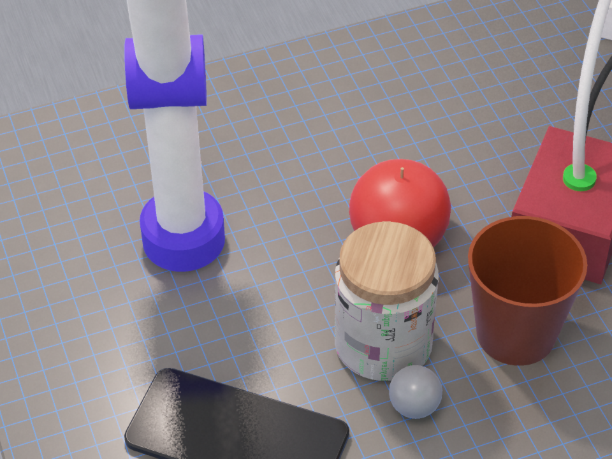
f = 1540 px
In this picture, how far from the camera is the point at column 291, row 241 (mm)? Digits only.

1284

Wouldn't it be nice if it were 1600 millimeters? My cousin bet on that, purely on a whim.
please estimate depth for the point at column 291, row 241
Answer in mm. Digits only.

1284

